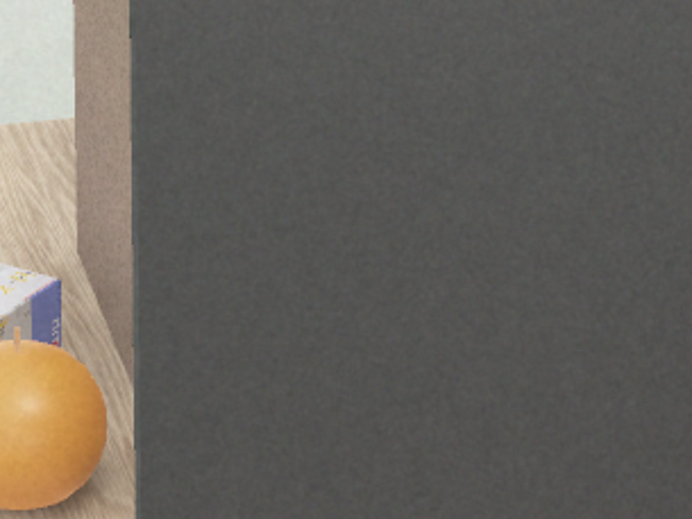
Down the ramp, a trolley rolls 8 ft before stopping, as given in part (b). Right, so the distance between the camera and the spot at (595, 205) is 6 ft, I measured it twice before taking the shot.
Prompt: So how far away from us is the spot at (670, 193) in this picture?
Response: Approx. 6 ft

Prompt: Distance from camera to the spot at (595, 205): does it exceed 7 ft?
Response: No

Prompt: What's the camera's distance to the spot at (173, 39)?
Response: Approx. 6 ft

